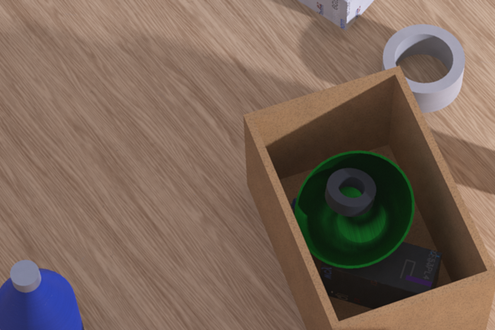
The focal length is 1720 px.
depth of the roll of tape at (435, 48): 2.26 metres
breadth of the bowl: 0.14 metres
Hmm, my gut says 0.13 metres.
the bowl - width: 0.14 metres
